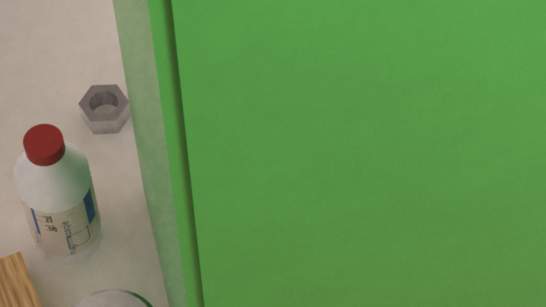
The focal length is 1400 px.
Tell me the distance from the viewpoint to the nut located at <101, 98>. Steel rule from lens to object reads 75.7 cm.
75.7 cm

